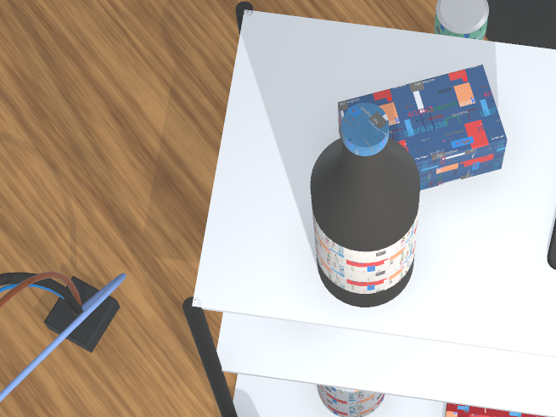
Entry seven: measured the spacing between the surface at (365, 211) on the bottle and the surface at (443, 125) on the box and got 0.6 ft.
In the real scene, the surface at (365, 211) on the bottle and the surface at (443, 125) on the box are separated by 0.6 ft, point to point.
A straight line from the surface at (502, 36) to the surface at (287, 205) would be 4.7 ft long.
